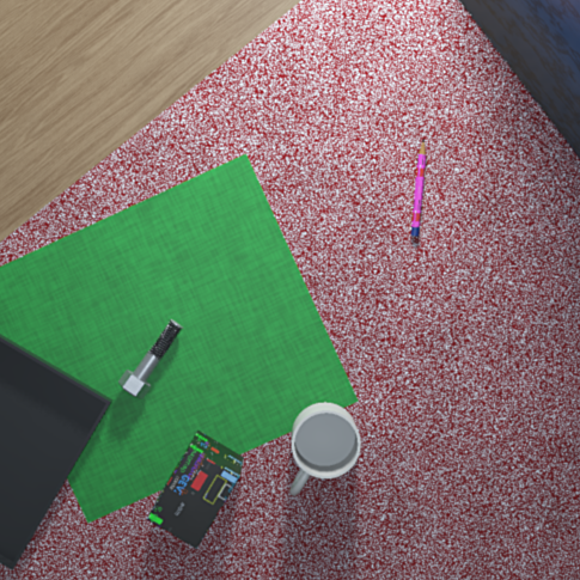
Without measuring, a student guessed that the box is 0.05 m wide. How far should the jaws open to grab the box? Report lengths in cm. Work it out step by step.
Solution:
Depth ≈ 174.7 cm
Opposite edges: (171, 474), (222, 505)
Span in pixels = sqrt((222 - 171)^2 + (505 - 474)^2) = 60 px
Focal length ≈ 1580 px
True span = depth * span in pixels / focal length = 174.7 * 60 / 1580 = 6.6 cm
